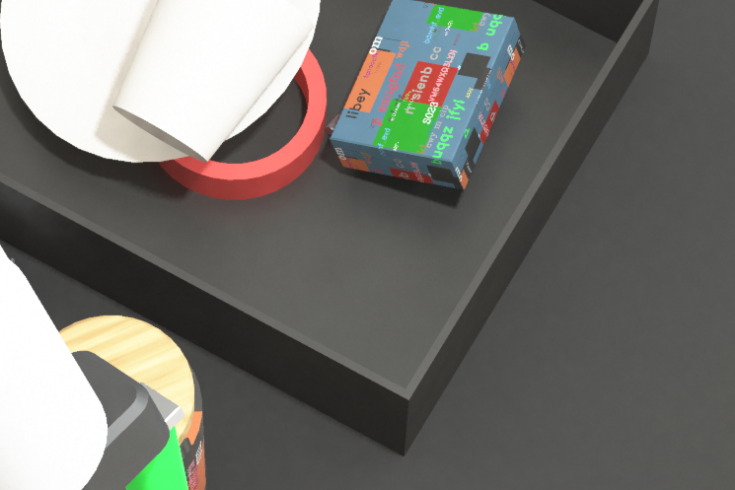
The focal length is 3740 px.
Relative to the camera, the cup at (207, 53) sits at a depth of 1.82 m.
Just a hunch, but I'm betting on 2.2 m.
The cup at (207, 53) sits 1.82 m from the camera.
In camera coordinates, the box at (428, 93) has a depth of 1.88 m.
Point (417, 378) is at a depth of 1.79 m.
